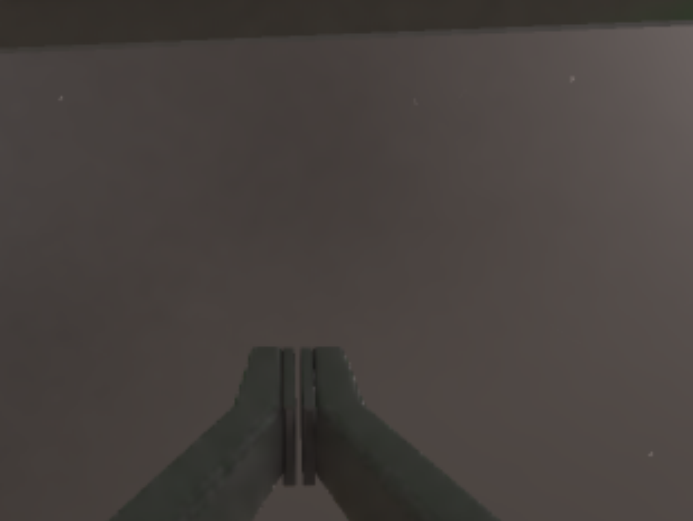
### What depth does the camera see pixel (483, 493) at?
Around 0.2 m.

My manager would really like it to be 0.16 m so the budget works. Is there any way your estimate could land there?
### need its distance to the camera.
Looks like 0.2 m.

